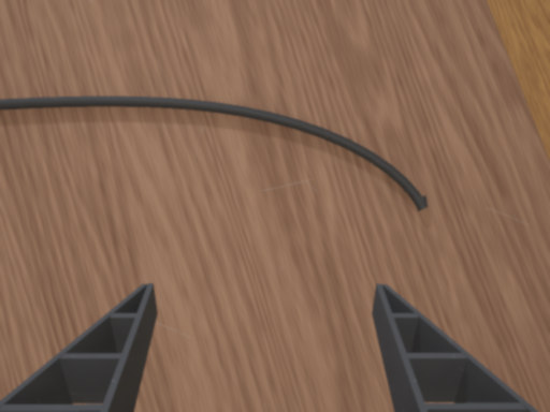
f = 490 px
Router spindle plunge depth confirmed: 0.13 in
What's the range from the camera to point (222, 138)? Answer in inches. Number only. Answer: 12.7
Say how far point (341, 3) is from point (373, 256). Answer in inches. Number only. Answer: 6.9
